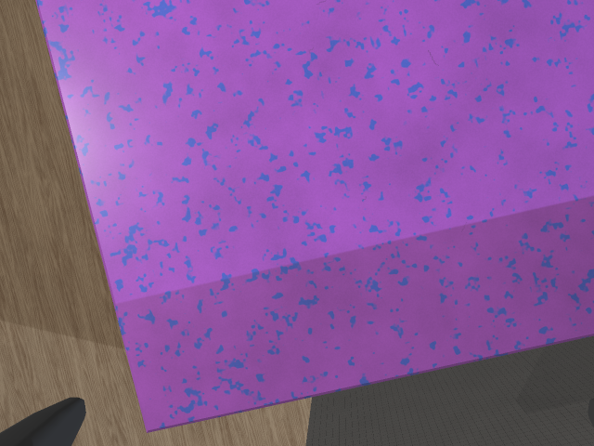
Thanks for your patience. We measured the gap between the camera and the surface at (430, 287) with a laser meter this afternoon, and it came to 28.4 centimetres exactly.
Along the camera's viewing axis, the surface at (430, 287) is 28.4 centimetres out.
